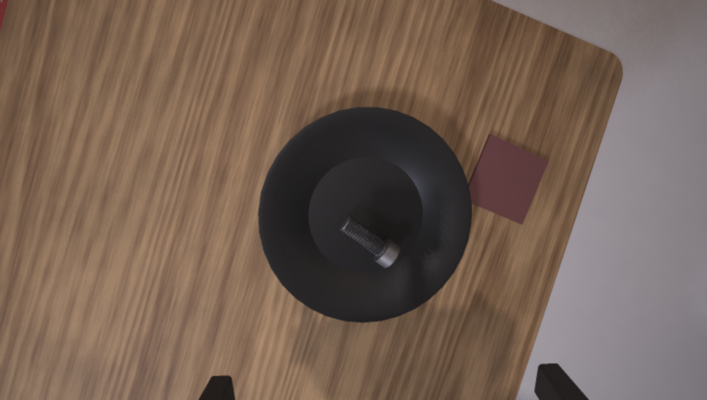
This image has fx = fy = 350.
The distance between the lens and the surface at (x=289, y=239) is 235 millimeters.
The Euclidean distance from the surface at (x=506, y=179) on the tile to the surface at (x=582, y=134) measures 75 millimeters.
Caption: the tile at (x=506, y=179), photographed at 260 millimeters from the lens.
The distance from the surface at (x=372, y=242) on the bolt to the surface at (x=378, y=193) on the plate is 36 millimeters.
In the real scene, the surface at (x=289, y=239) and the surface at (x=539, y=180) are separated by 192 millimeters, point to point.
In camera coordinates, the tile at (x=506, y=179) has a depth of 260 millimeters.
